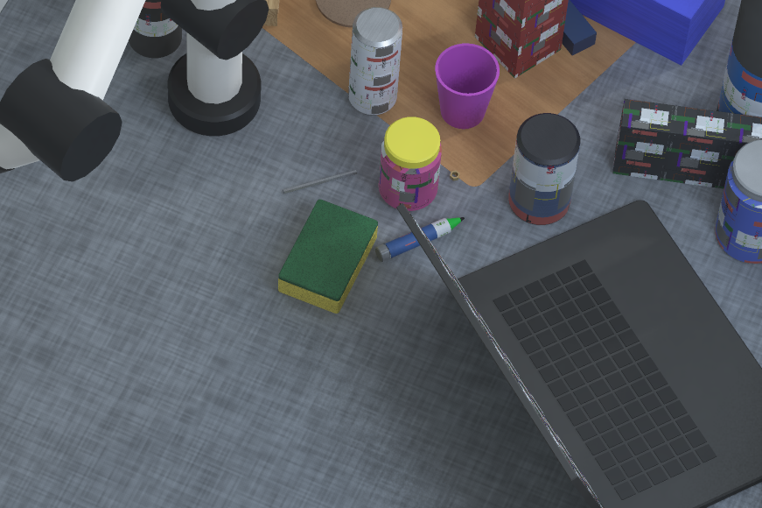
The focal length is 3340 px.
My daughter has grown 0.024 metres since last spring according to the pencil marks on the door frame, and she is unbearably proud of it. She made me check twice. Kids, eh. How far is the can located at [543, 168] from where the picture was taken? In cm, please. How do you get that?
True span: about 6.5 cm
Edge pixels: (512, 164), (575, 173)
Span in pixels = sqrt((575 - 512)^2 + (173 - 164)^2) = 64 px
Depth = focal length * true span / span in pixels = 3340 * 6.5 / 64 = 339.2 cm
